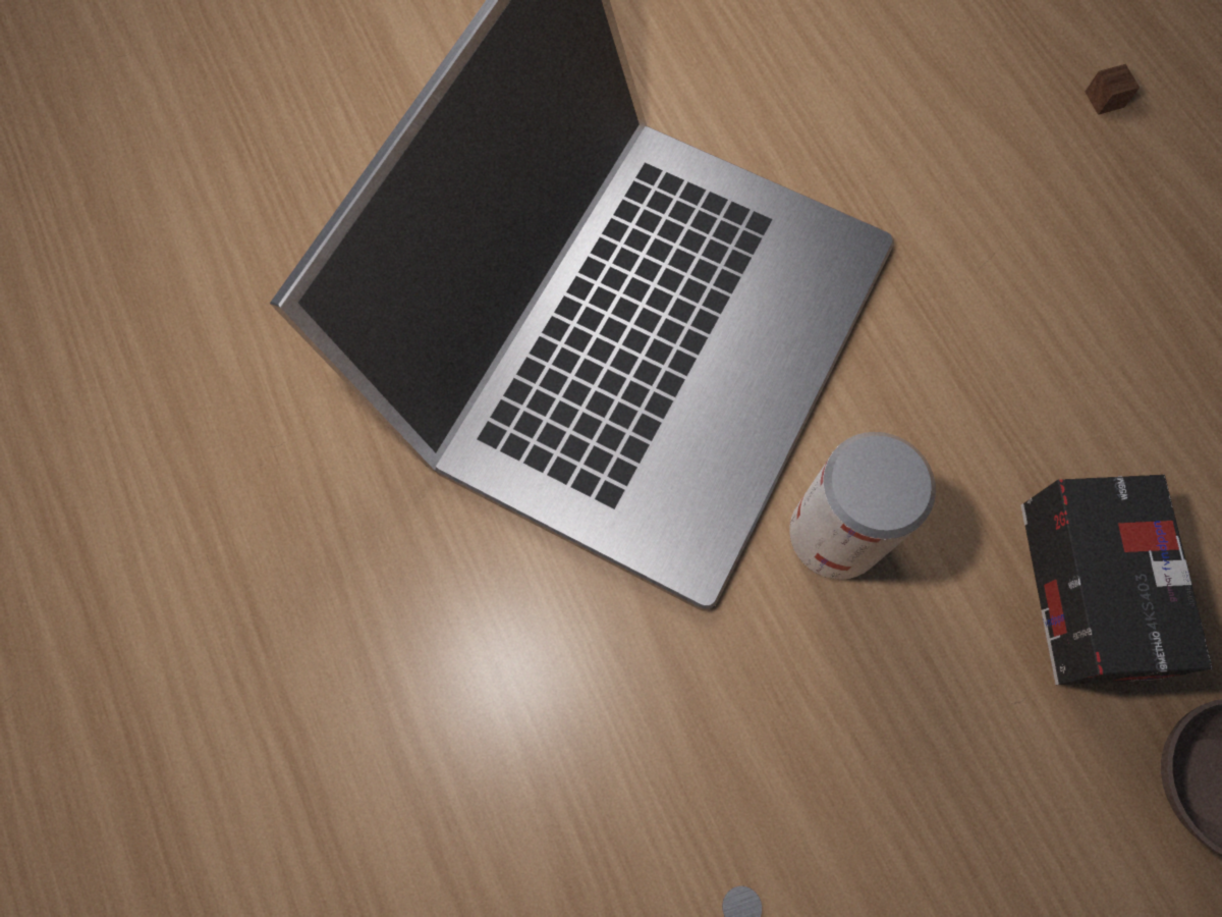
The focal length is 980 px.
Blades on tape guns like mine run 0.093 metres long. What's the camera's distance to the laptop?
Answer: It's about 0.733 metres away.
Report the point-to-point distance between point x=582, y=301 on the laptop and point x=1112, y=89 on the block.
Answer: About 0.461 metres, straight-line.
